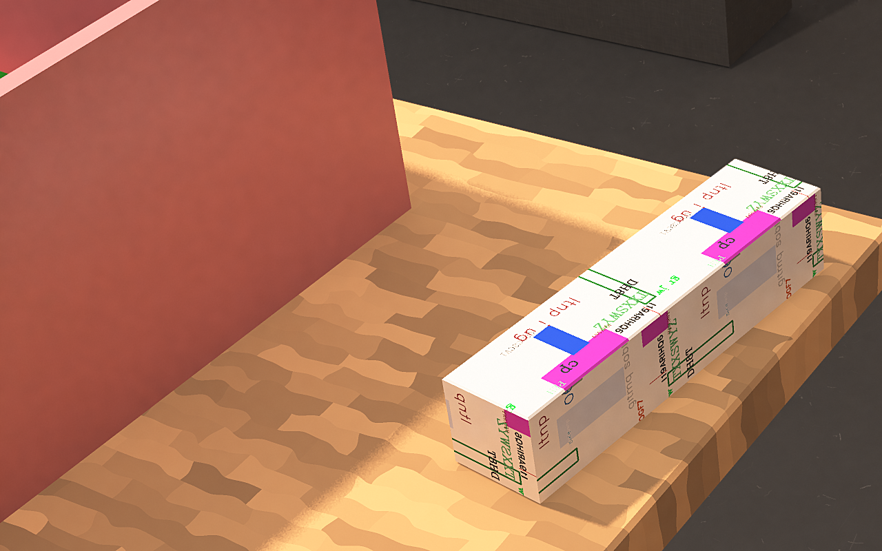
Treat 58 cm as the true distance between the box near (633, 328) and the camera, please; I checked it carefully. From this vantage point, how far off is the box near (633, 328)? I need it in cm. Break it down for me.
Depth = 58.0 cm (your figure)
Answer: 58.0 cm
